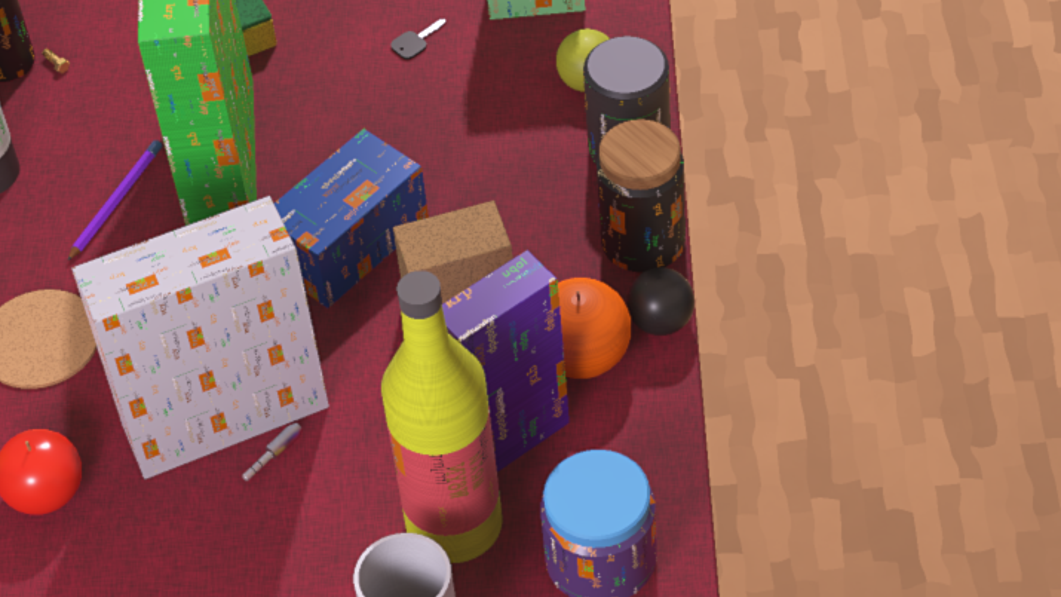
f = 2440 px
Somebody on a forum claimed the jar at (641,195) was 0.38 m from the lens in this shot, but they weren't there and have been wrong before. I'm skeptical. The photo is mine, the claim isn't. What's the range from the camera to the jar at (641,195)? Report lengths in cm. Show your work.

Actual size ≈ 7.0 cm
Edge pixels: (598, 197), (682, 194)
Apparent size = √((682 - 598)² + (197 - 194)²) = 84 px
Depth = focal length × actual size / apparent size = 2440 × 7.0 / 84 = 203.3 cm
